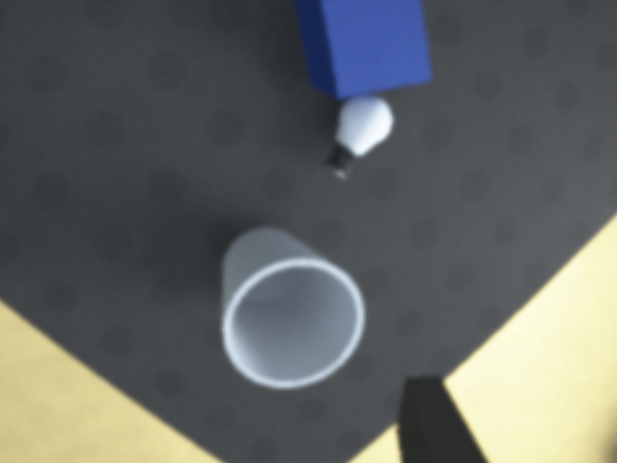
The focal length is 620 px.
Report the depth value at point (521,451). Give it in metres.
Around 1.605 m.
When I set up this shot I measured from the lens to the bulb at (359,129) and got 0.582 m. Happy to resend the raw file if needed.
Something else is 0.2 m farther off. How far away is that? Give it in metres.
Going by the figure you gave, it's 0.782 m.
